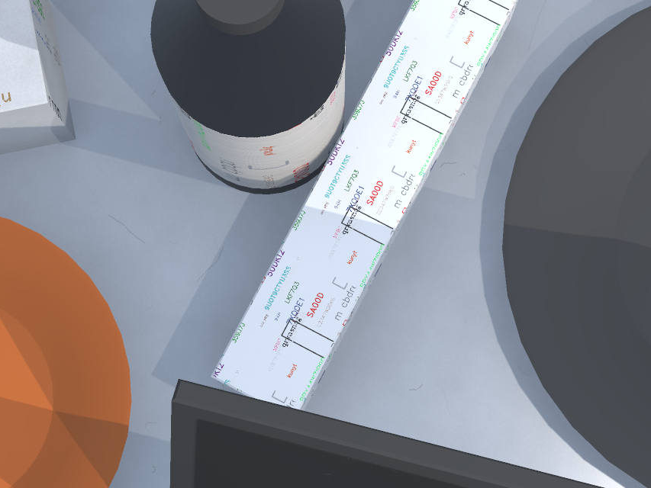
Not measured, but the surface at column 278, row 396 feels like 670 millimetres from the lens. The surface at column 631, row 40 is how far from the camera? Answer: 721 millimetres
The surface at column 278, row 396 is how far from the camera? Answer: 668 millimetres
